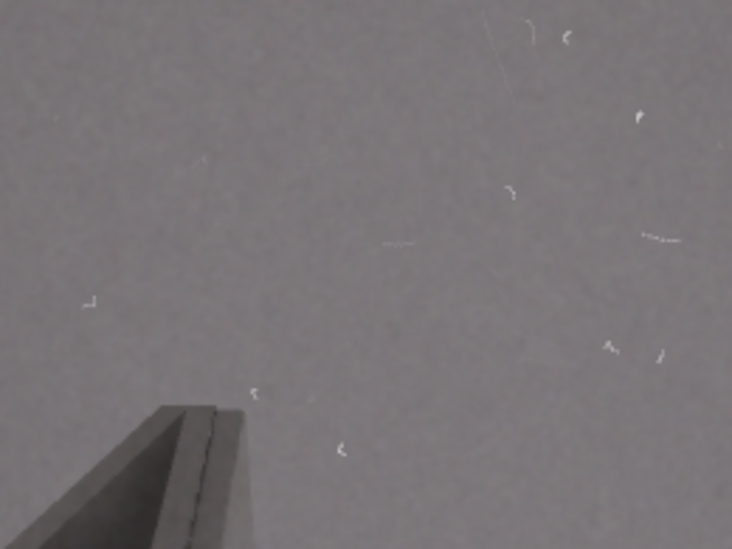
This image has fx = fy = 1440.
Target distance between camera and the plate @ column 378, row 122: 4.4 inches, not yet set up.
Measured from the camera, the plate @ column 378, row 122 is 5.7 inches away.
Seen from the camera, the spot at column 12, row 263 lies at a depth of 5.3 inches.
